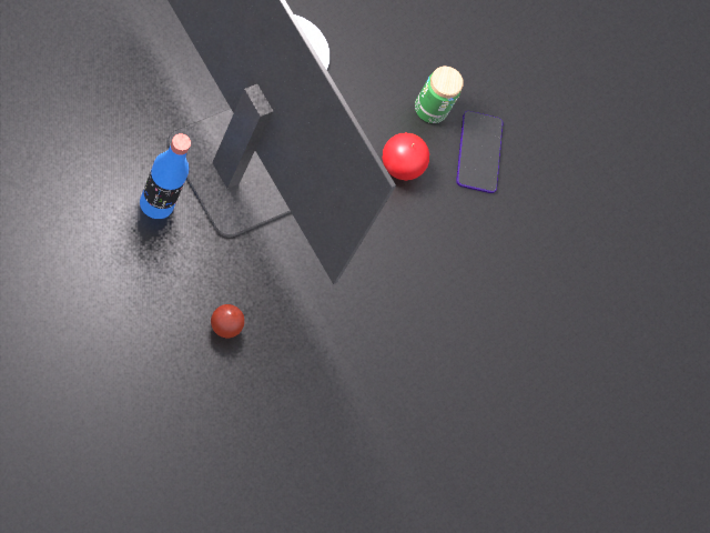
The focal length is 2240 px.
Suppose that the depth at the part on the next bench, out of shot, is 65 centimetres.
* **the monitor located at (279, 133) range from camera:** 369 centimetres.
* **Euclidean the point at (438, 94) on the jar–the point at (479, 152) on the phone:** 15 centimetres.
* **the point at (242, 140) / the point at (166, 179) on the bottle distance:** 15 centimetres.
